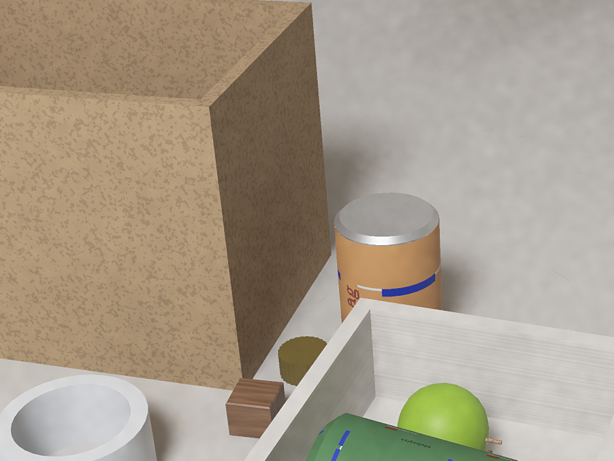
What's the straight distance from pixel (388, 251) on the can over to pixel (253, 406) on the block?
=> roughly 138 millimetres
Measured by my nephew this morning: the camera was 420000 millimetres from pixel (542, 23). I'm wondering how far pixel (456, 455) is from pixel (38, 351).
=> roughly 427 millimetres
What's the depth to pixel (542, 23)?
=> 420000 millimetres can't be right. It looks like about 1538 millimetres.
